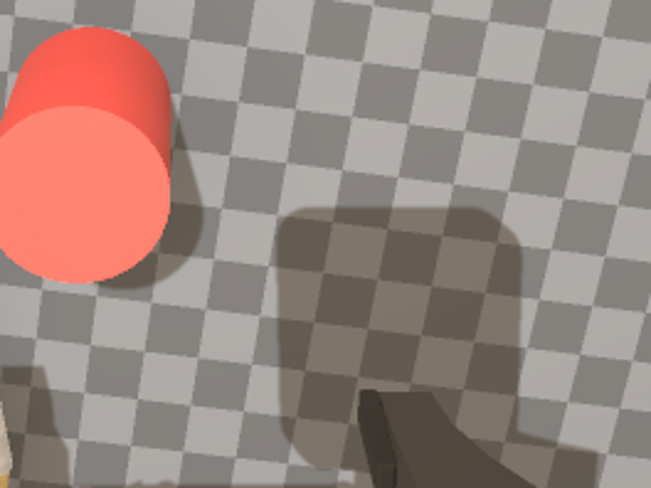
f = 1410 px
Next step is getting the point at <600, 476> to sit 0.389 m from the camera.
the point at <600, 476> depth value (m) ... 0.346
